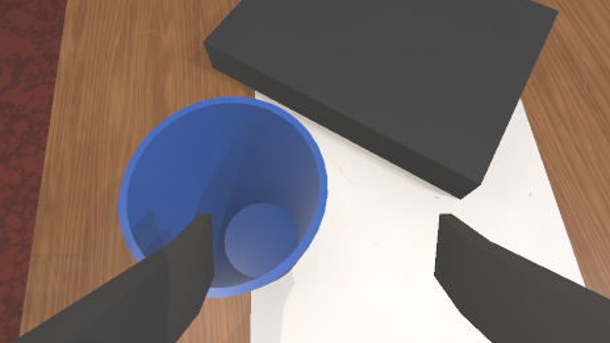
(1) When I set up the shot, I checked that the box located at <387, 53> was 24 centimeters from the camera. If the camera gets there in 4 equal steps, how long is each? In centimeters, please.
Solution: It works out to 6 centimeters.
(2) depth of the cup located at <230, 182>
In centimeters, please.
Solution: 19.6 centimeters from the camera.
